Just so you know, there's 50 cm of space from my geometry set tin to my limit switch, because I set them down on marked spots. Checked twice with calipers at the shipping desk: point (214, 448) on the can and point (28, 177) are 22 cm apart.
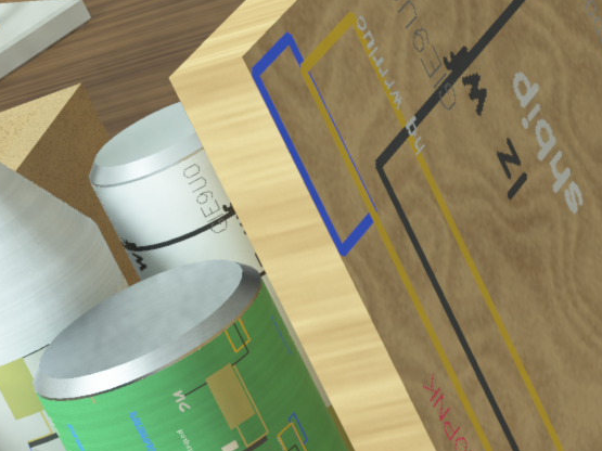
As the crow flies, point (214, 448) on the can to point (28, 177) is 22 cm.
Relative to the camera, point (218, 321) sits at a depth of 105 cm.
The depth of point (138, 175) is 113 cm.
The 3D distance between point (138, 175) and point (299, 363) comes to 9 cm.
